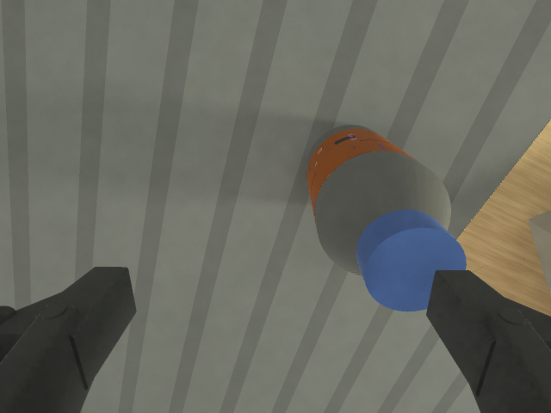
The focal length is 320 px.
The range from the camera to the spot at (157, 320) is 10 inches.
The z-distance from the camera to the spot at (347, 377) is 11 inches.
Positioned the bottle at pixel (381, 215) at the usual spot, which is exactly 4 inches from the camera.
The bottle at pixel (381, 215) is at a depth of 4 inches.
